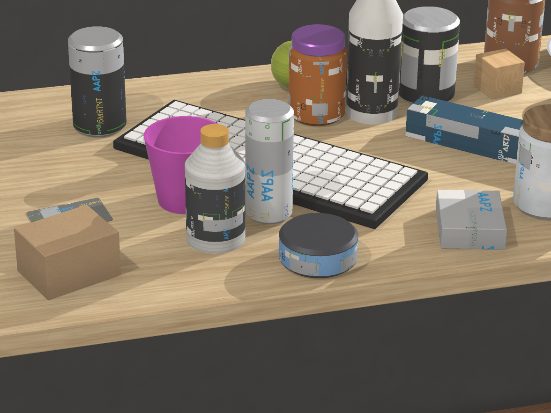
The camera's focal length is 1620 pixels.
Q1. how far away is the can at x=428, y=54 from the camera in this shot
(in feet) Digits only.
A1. 6.6

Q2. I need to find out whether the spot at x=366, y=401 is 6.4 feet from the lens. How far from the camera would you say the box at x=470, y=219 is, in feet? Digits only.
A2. 5.8

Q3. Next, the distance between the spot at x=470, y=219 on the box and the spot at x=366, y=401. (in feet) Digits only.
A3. 3.3

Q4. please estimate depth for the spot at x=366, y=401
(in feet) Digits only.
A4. 9

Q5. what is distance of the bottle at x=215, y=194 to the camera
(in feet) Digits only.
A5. 5.6

